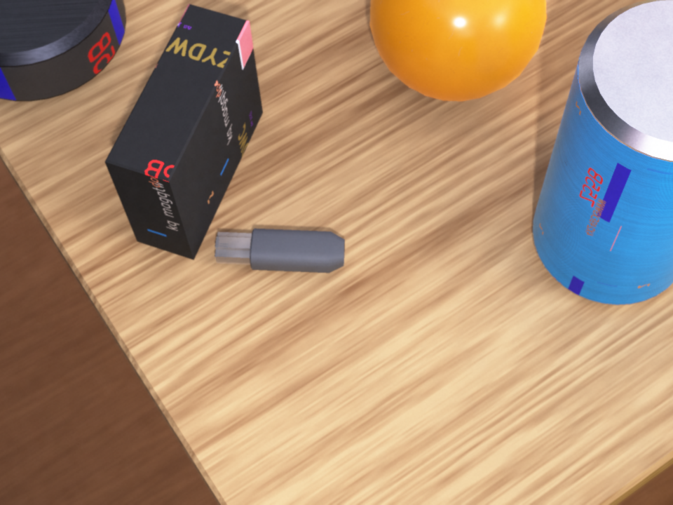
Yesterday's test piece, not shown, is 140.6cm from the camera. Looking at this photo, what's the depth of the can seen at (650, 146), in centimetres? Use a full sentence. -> The distance from the camera to the can seen at (650, 146) is 35.4cm.
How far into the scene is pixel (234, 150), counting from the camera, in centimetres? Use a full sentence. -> The camera is separated from pixel (234, 150) by 48cm.
